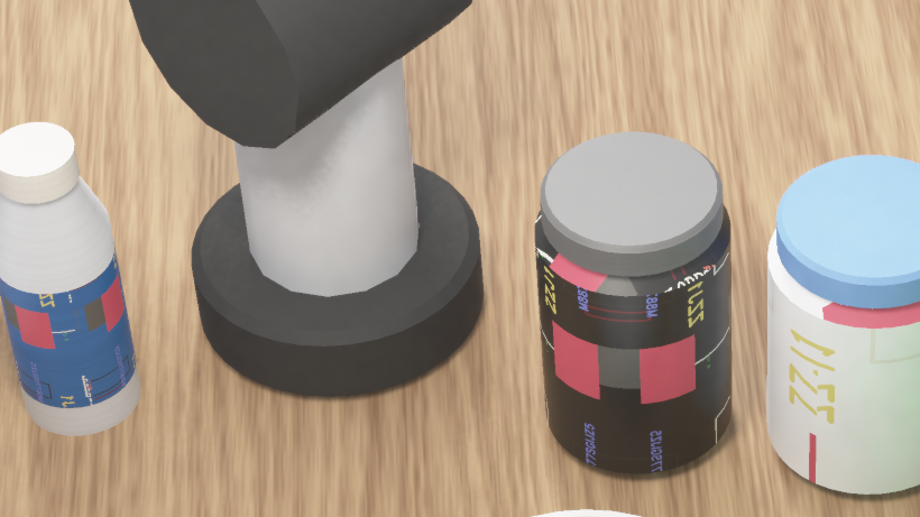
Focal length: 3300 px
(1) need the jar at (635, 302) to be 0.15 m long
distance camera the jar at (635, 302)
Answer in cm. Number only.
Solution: 117.8
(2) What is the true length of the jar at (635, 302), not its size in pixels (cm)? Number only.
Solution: 12.9
